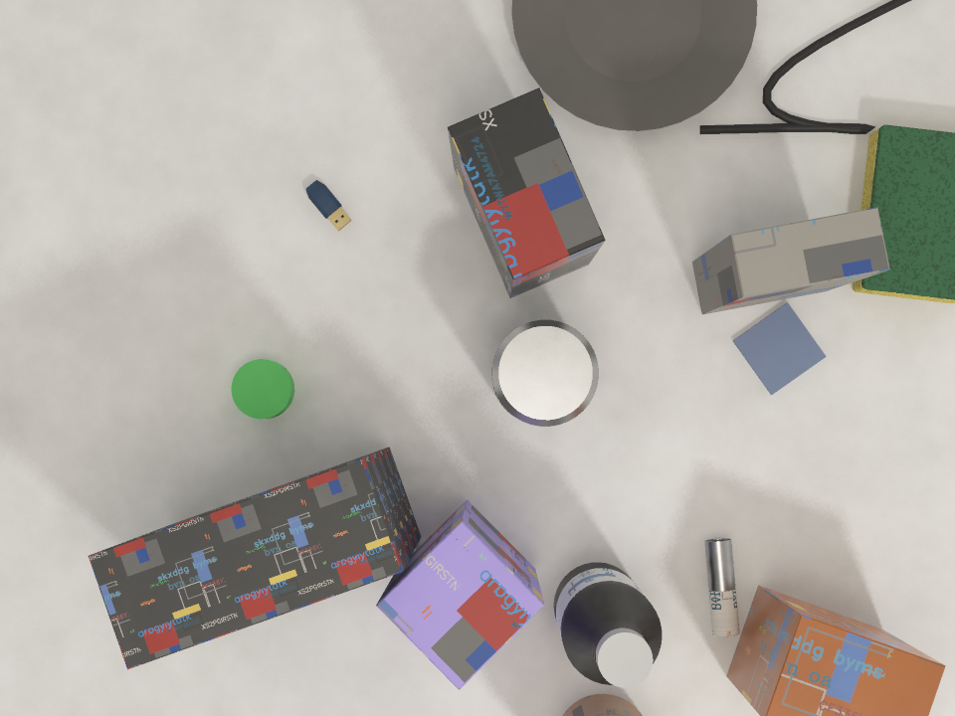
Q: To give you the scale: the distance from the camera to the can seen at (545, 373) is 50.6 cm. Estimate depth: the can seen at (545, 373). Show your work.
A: Depth = 50.6 cm (from the question)
Answer: 50.6 cm
